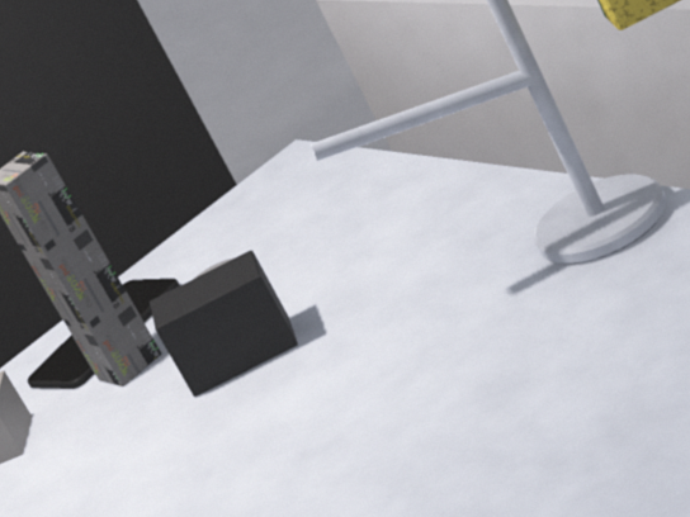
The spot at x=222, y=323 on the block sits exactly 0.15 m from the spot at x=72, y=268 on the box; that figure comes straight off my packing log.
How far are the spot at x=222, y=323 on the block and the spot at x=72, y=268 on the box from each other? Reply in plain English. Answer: The answer is 0.15 m.
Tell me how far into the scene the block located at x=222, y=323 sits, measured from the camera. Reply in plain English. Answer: 1.77 m.
